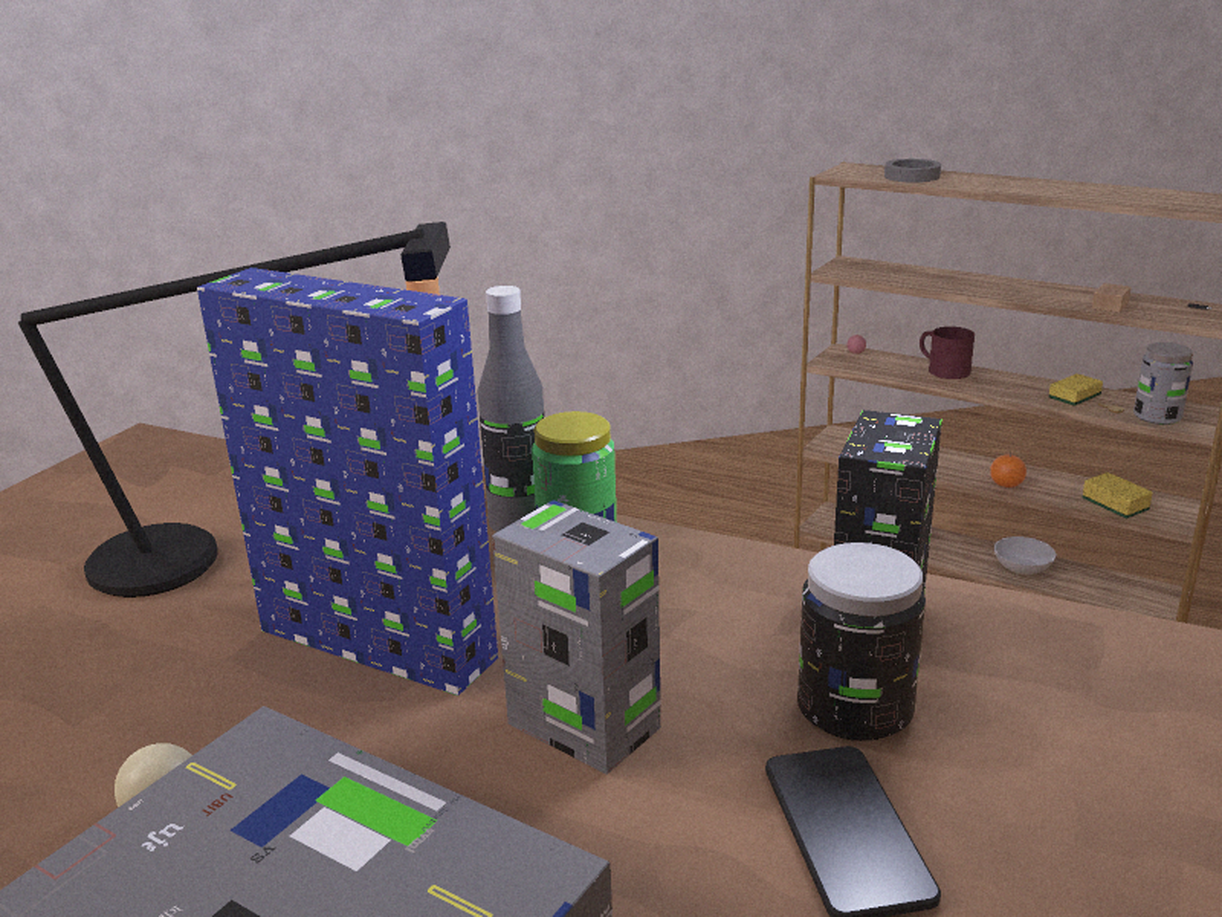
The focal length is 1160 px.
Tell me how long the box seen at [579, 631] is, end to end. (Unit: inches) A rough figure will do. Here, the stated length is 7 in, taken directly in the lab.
7 in.
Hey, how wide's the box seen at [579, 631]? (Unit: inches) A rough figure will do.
4 in.
